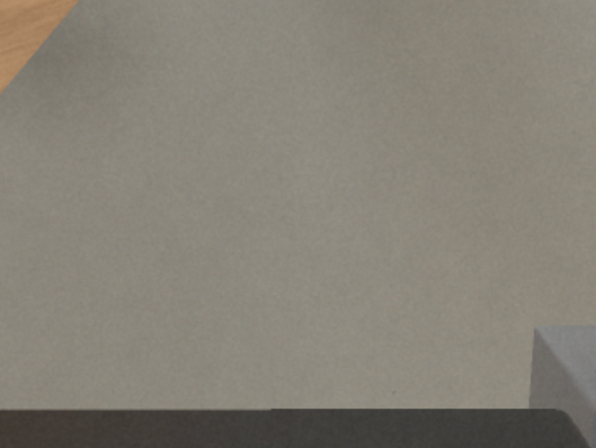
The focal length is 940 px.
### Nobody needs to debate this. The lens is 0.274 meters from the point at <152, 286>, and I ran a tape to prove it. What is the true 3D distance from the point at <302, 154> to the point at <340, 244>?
I get 0.028 meters.

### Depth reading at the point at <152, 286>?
It's 0.274 meters.

